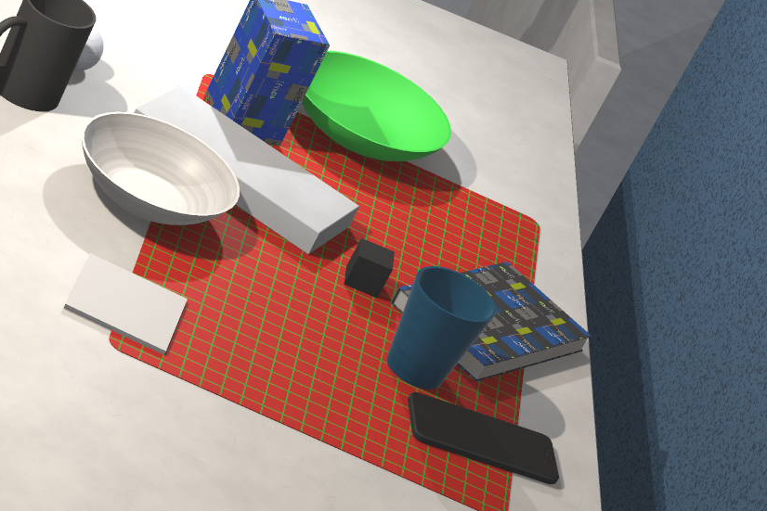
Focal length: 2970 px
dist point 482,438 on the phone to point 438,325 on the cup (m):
0.1
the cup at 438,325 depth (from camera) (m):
2.8
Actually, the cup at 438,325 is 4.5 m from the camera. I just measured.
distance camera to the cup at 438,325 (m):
4.5
